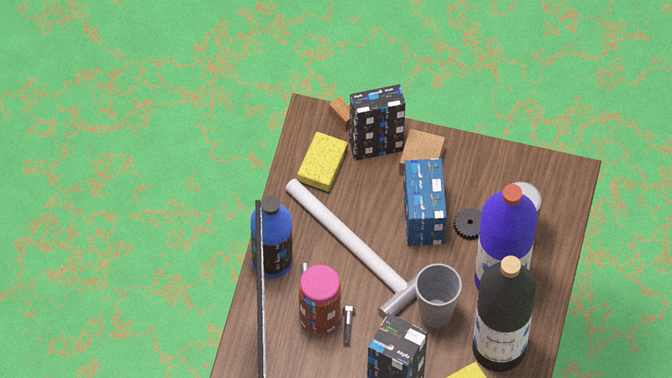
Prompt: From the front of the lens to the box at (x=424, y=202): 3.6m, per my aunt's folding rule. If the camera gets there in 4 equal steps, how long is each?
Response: 0.9m

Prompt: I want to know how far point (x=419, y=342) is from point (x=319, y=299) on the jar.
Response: approximately 0.17m

